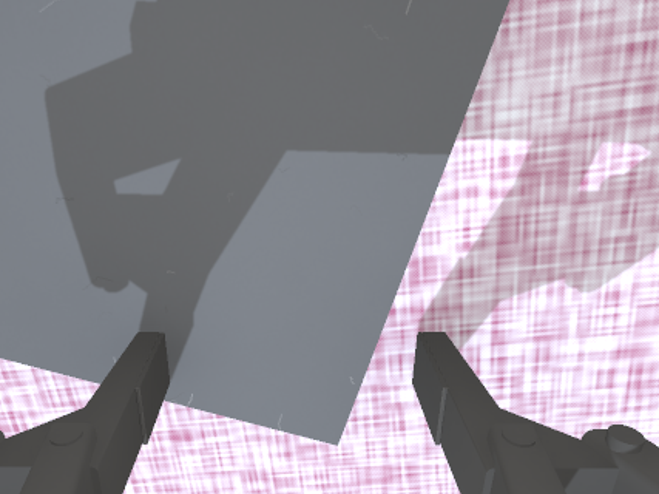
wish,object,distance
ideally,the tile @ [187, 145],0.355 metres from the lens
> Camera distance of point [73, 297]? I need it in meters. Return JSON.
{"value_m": 0.105}
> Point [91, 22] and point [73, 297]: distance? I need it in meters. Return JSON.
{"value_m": 0.052}
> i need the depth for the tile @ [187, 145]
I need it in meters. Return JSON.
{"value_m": 0.097}
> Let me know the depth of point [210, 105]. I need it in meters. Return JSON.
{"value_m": 0.095}
